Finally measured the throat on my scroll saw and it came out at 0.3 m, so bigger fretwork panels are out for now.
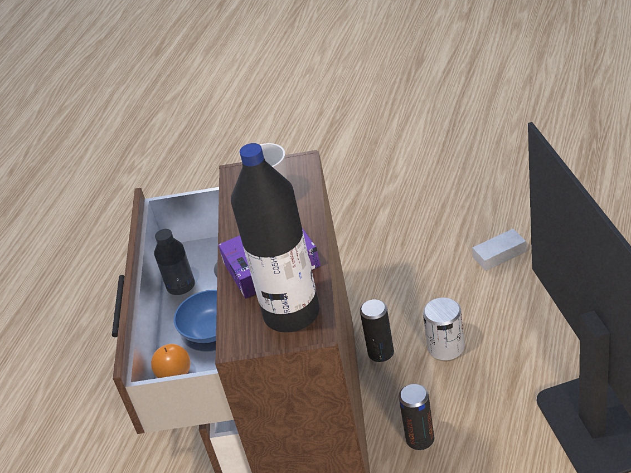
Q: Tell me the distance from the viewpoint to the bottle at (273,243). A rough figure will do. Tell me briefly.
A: Roughly 1.4 m.
